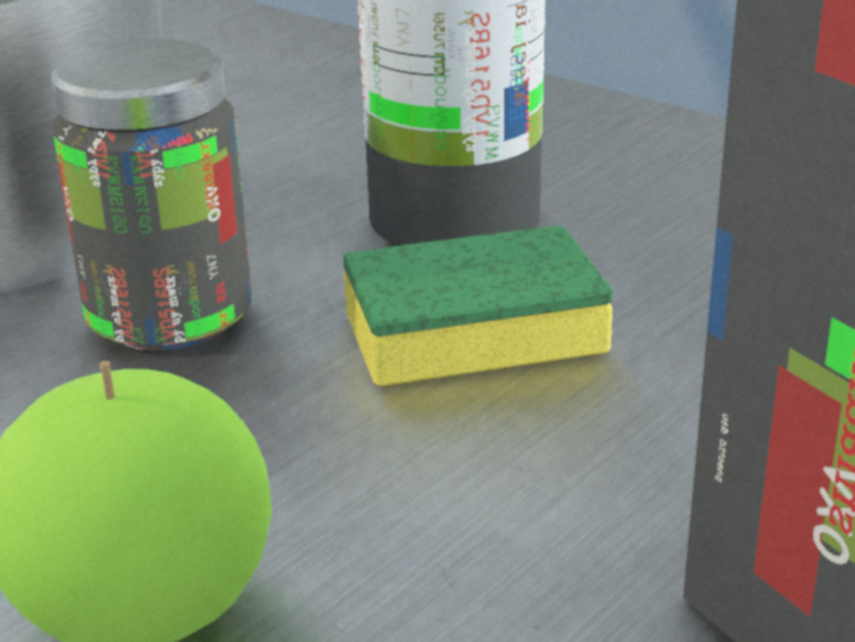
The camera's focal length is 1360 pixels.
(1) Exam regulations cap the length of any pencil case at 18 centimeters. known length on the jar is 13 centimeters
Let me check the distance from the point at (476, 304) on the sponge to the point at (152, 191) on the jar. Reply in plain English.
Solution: It comes to 13.6 centimeters.
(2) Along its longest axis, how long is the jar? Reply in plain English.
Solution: 13 centimeters end to end.
